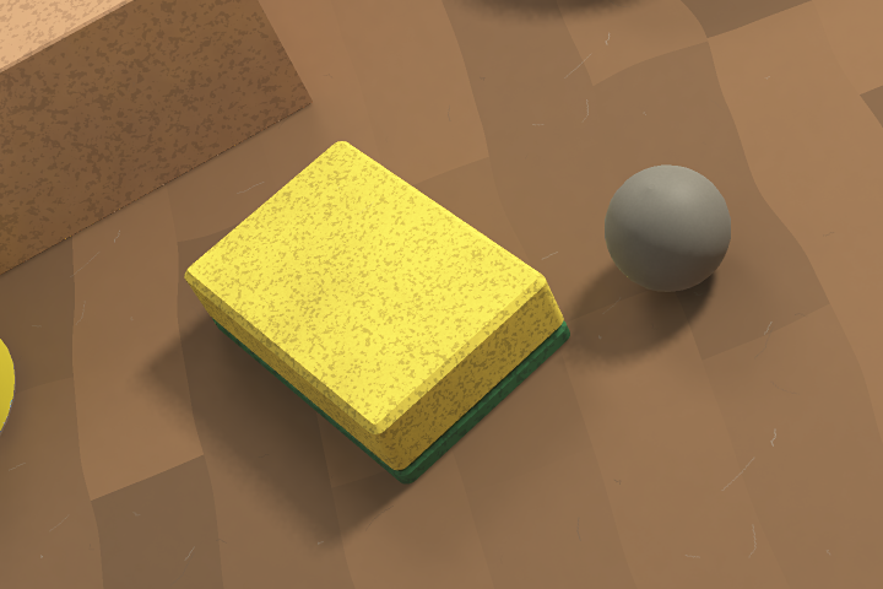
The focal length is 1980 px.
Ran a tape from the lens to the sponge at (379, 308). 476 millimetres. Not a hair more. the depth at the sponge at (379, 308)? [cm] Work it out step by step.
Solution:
Depth ≈ 47.6 cm (from the question)
Answer: 47.6 cm
